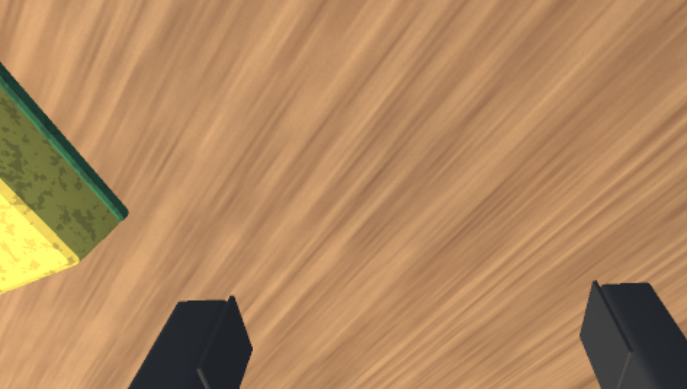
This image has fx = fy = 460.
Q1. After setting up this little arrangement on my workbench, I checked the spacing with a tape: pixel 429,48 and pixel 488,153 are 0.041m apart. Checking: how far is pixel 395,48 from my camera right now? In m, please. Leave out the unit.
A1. 0.147

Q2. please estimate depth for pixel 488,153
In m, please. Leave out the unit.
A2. 0.157

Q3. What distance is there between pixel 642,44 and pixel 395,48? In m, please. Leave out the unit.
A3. 0.076

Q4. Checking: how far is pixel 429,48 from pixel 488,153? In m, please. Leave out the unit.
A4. 0.041

